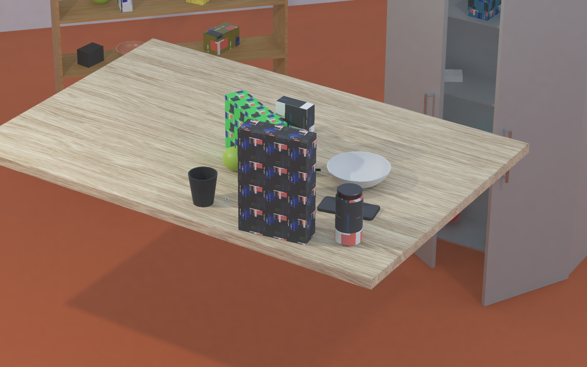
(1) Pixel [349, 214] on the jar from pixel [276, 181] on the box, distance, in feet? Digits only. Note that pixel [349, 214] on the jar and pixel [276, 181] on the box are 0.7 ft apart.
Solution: 0.7
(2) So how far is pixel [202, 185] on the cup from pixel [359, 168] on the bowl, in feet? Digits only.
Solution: 1.6
